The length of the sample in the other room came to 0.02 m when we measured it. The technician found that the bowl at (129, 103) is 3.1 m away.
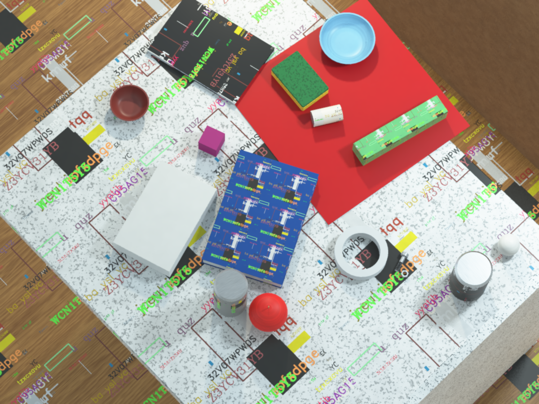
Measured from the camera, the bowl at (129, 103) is 3.1 m away.
